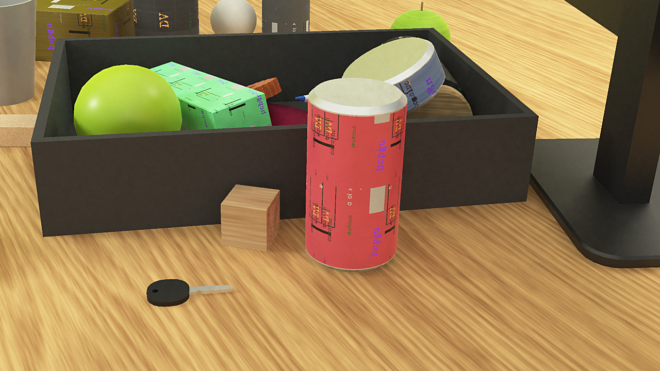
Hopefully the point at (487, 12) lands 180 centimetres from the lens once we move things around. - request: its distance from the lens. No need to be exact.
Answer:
Depth: 127 centimetres.
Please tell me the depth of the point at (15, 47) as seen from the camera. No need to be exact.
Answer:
I'd estimate 84 centimetres.
